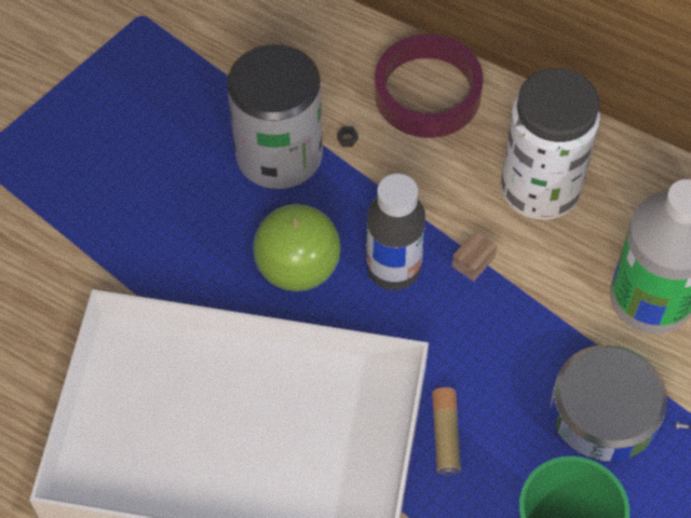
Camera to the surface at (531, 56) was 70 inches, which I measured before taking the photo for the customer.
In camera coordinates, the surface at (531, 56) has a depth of 70 inches.
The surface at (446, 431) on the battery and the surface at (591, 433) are 4.3 inches apart.
